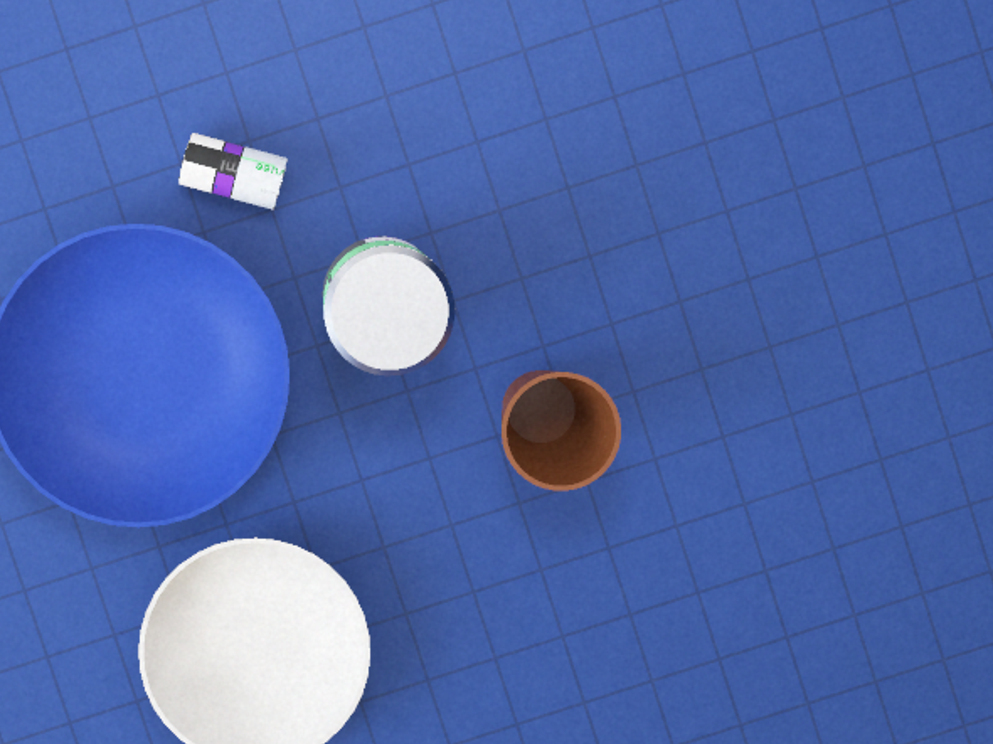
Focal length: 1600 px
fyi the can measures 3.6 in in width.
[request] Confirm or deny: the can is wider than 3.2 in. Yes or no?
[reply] yes
